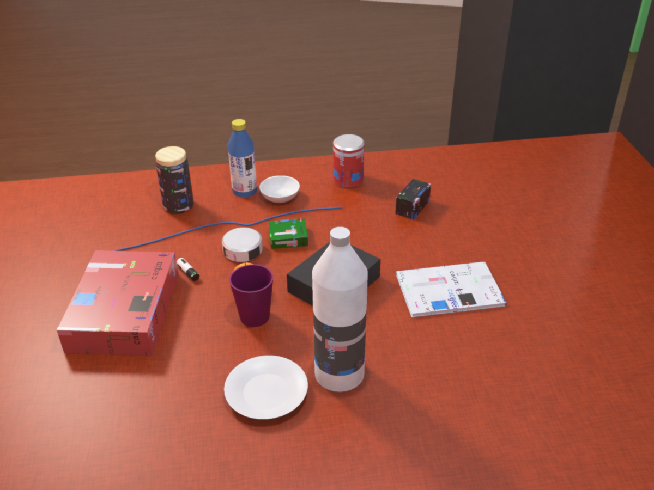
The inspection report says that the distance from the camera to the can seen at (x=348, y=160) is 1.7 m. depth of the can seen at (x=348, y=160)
1.7 m
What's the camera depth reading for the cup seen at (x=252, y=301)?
1.3 m
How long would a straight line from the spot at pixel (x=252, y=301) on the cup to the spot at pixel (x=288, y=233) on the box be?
0.3 m
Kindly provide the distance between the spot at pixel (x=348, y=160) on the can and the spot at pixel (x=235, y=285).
0.5 m
